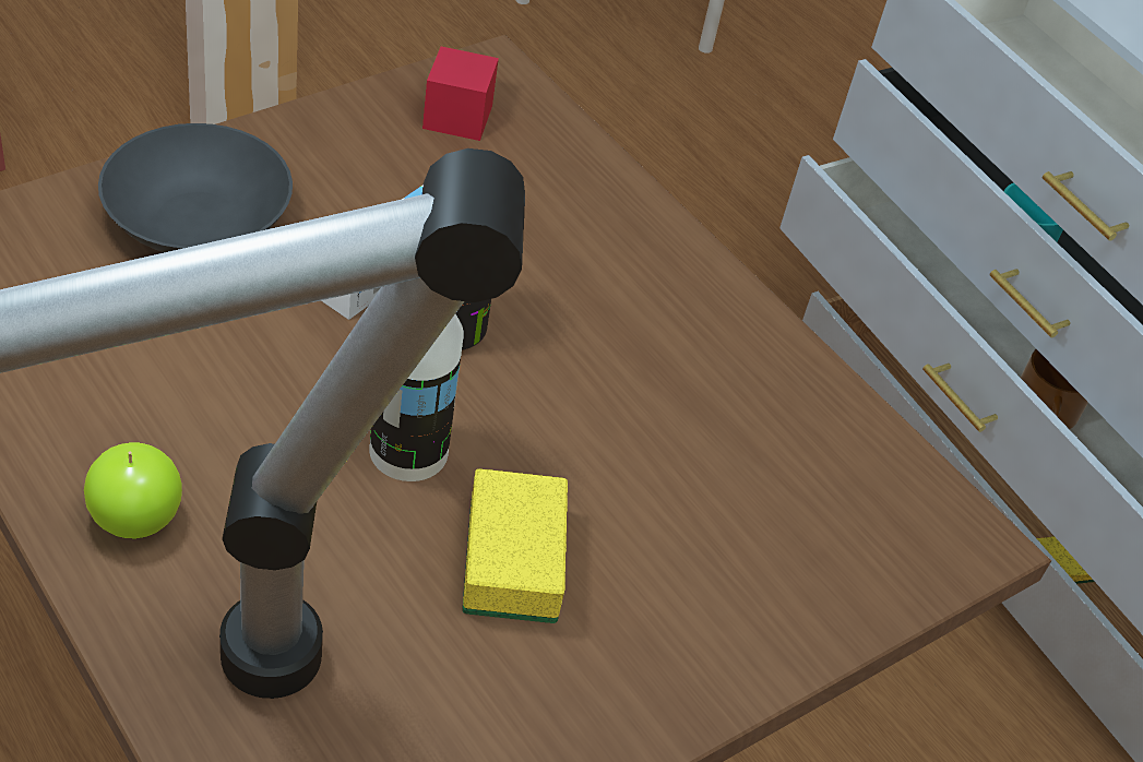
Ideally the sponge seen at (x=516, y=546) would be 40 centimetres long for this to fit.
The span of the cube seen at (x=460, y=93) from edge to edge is 6.4 centimetres.
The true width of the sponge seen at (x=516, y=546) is 7 centimetres.
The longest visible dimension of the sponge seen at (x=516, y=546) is 11.2 centimetres.
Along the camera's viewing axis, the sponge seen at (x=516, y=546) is 117.5 centimetres out.
